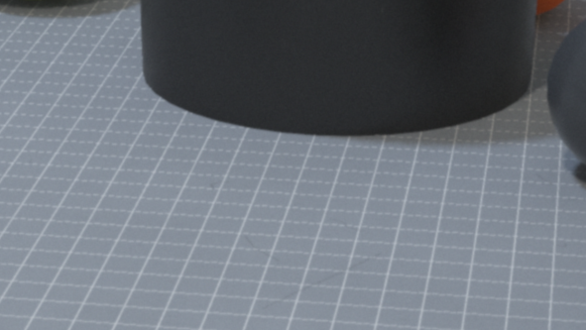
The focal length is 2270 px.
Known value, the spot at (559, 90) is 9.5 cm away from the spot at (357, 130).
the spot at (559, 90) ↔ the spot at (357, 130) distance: 9.5 cm
